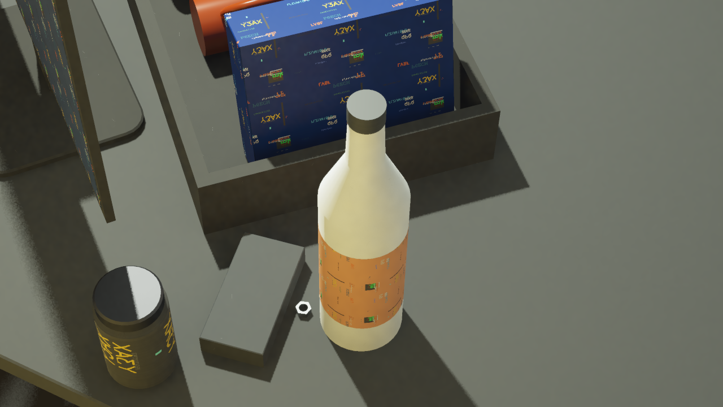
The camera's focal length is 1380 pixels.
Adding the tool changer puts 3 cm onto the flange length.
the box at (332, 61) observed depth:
128 cm
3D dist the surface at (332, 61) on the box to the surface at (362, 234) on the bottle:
23 cm
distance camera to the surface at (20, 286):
129 cm
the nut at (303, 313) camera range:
127 cm
